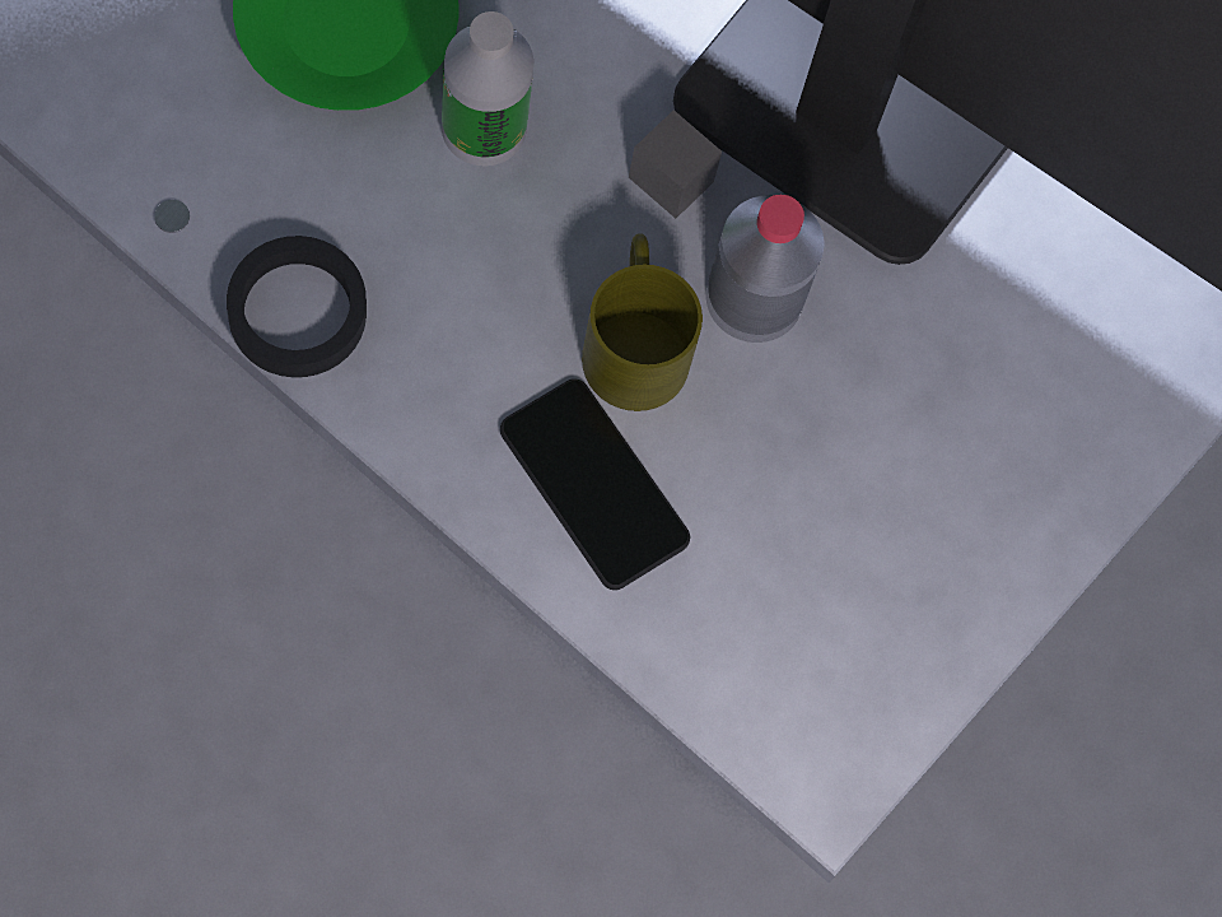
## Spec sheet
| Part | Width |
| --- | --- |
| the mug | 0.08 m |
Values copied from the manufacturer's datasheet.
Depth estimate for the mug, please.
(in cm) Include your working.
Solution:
Actual size = 8.0 cm (given)
Opposite edges: (591, 309), (696, 339)
Apparent size = √((696 − 591)² + (339 − 309)²) = 109 px
Focal length ≈ 2760 px
Depth = focal length × actual size ÷ apparent size = 2760 × 8.0 ÷ 109 = 202.6 cm
